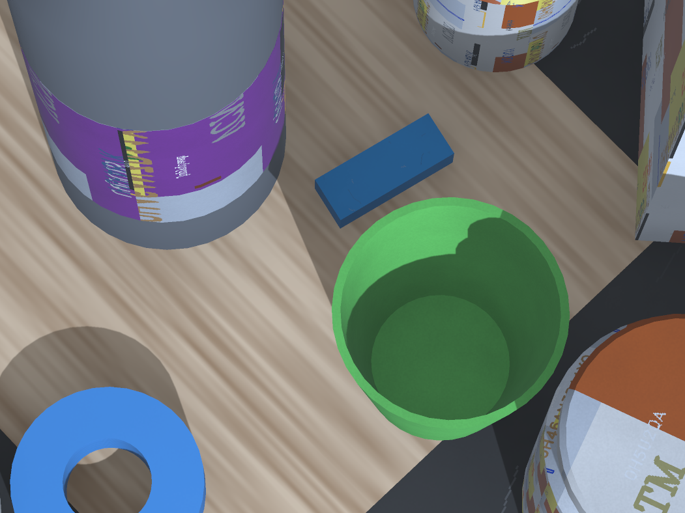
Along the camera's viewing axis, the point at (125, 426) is 1.098 m out.
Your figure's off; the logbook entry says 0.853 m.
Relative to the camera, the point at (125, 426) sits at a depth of 0.853 m.
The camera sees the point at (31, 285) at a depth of 0.878 m.
